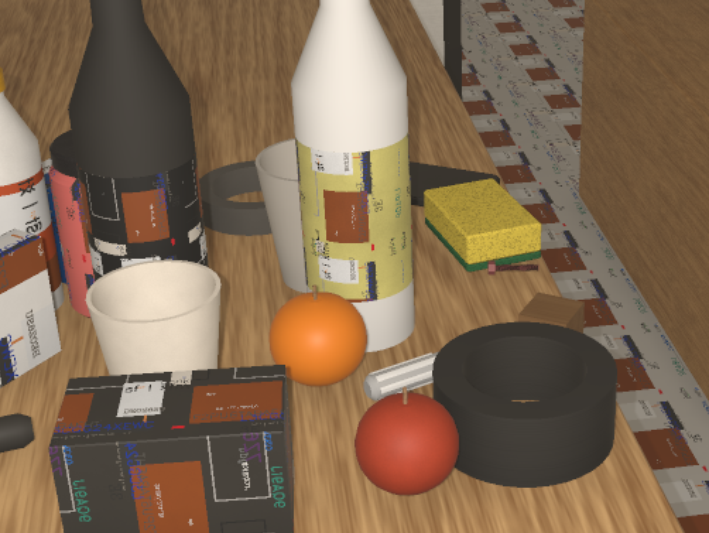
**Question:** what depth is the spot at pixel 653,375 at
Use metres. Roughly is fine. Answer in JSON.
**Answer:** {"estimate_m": 2.21}

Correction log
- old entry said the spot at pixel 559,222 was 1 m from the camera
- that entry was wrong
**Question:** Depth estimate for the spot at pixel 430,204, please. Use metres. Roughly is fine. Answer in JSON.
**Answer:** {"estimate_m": 1.08}

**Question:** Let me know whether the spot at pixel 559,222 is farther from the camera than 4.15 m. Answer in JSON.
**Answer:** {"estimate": false}

